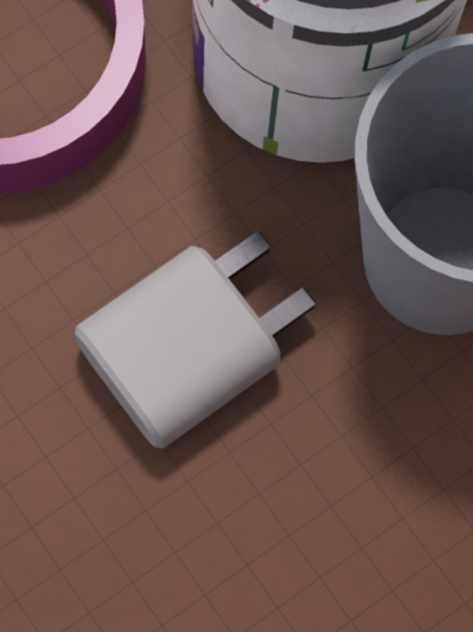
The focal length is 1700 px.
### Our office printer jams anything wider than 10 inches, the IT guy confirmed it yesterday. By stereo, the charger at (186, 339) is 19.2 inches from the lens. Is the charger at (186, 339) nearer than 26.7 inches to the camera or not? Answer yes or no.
yes

